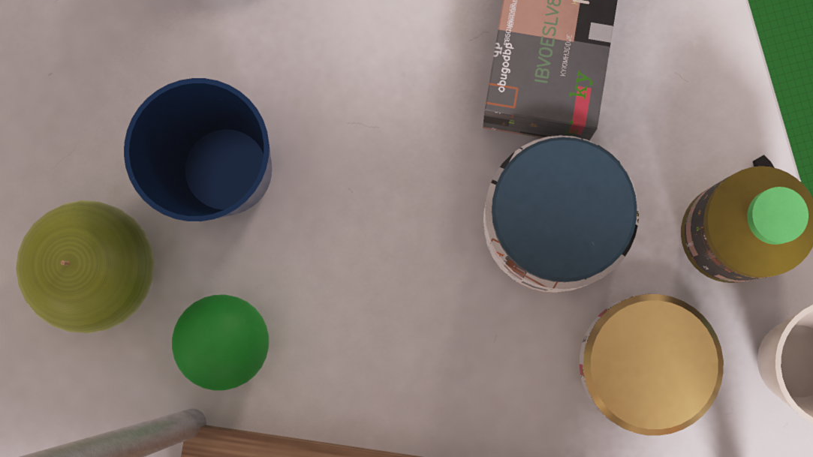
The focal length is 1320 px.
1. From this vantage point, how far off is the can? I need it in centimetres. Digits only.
79
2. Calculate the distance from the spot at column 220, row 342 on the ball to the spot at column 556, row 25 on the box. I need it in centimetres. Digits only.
27.1
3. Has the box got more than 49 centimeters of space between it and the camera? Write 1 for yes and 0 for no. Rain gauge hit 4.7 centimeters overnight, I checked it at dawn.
1
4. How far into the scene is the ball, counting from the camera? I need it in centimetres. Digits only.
76.6
